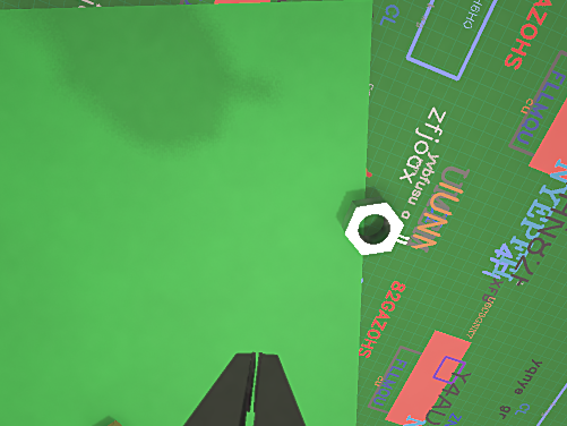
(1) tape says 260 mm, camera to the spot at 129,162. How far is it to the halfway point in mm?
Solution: 130
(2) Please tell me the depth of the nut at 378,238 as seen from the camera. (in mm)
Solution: 263
